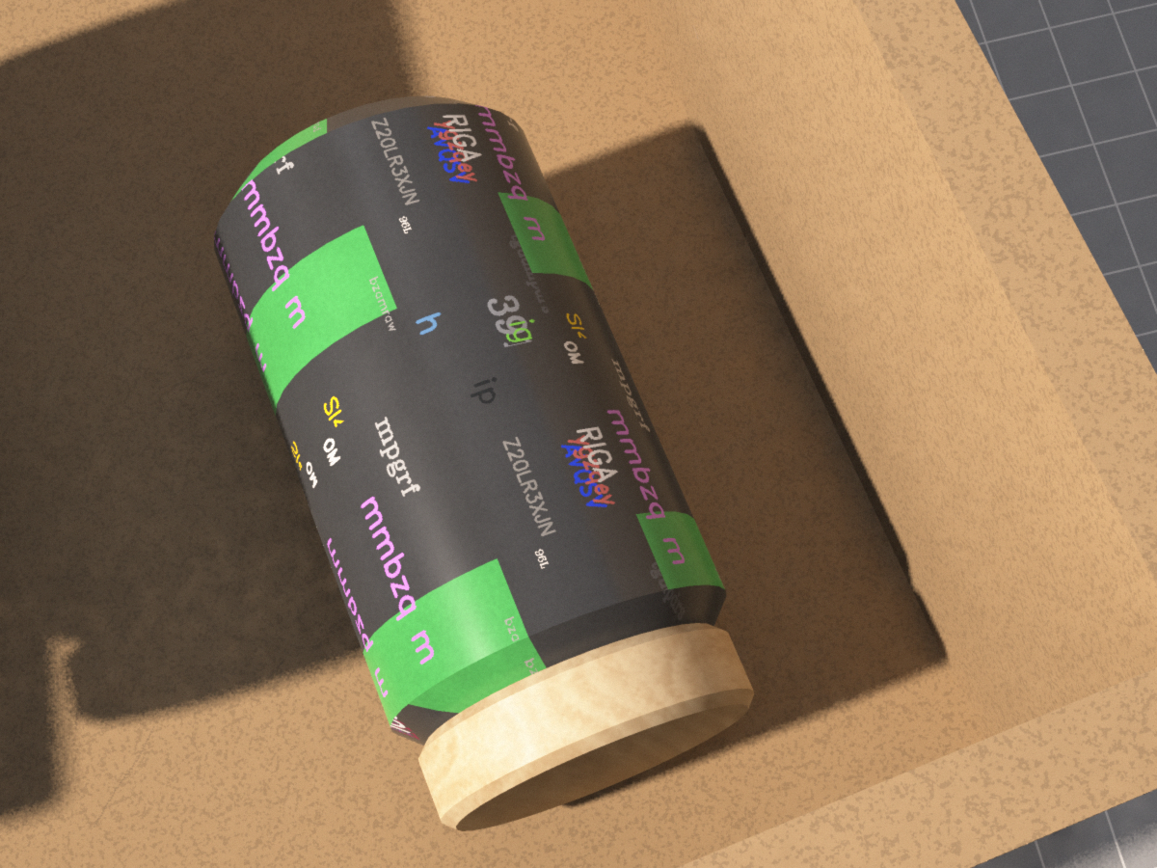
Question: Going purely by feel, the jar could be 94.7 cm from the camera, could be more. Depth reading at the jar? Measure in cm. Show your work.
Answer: True size ≈ 13.1 cm
Endpoints: (339, 113), (608, 786)
Size in the image = √((608 - 339)² + (786 - 113)²) = 725 px
Focal length ≈ 1790 px
Depth = focal length · true size / size in the image = 1790 · 13.1 / 725 = 32.3 cm
